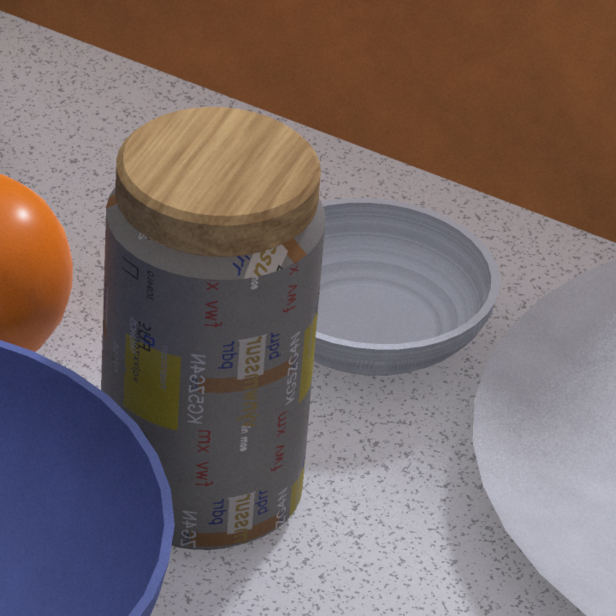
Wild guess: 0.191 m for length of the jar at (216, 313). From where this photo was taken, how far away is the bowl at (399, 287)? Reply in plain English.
The bowl at (399, 287) sits about 1.033 m away.

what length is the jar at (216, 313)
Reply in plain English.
Roughly 0.142 m.

